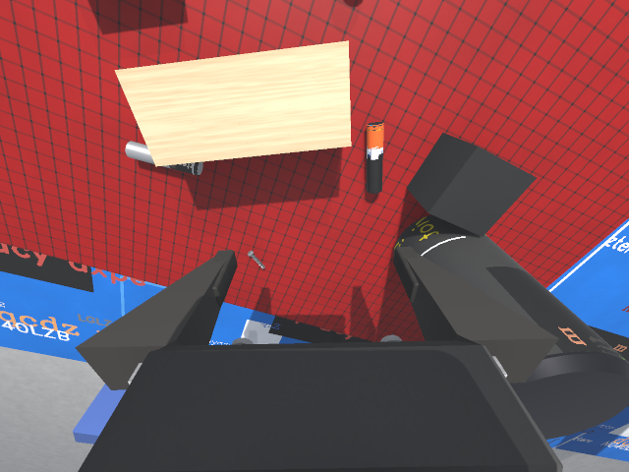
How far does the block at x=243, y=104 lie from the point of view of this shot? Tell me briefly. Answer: Looks like 4.7 inches.
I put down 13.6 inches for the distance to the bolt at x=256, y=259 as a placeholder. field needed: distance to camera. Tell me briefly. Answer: Roughly 8.3 inches from the viewpoint.
